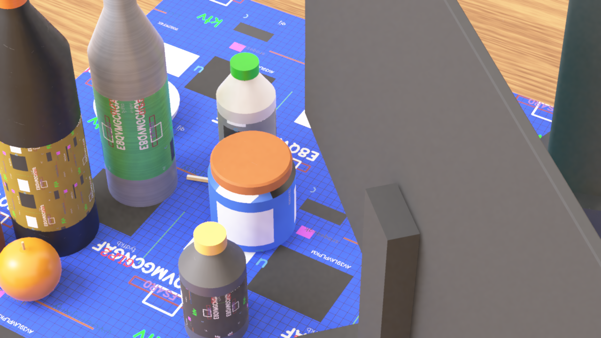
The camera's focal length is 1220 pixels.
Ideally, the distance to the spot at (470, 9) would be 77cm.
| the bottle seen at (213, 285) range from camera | 111cm |
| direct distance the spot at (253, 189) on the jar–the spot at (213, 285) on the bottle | 12cm |
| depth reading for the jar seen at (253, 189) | 119cm |
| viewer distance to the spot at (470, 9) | 294cm |
